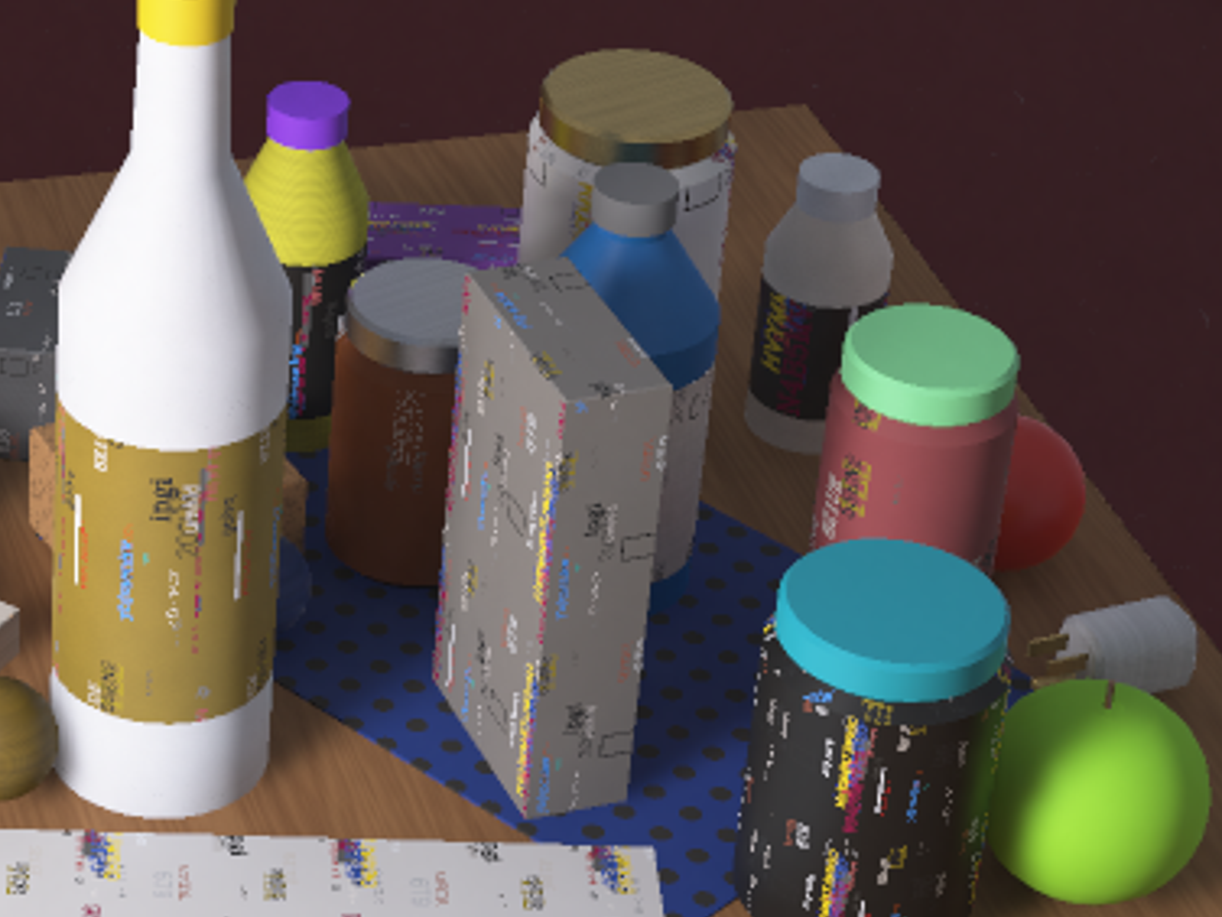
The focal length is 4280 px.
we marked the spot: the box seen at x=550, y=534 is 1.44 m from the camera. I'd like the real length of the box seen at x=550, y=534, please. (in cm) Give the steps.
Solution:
Distance from the camera ~ 144.0 cm (given)
Opposite edges: (529, 818), (573, 263)
Span in pixels = sqrt((573 - 529)**2 + (818 - 263)**2) = 557 px
Physical span = distance from the camera * span in pixels / focal length = 144.0 * 557 / 4280 = 18.7 cm
